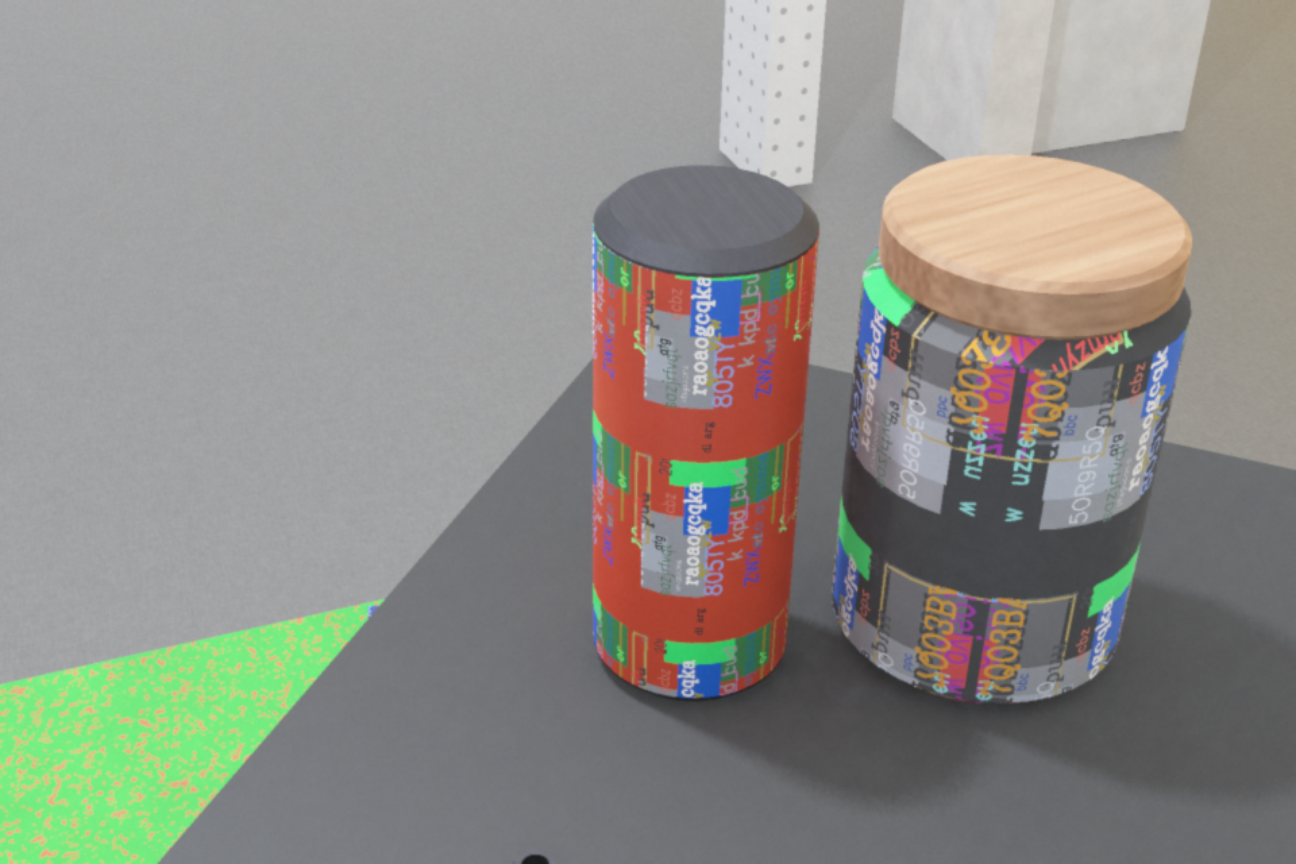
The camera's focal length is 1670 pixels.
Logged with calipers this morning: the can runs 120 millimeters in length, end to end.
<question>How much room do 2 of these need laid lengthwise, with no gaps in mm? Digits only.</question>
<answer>240</answer>
